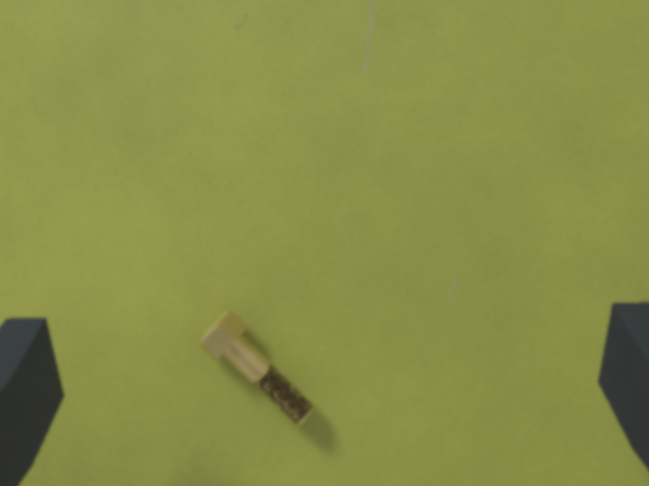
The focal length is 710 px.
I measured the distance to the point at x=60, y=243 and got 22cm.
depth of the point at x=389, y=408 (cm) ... 22
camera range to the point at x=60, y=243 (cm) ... 22
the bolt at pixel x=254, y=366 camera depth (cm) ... 21
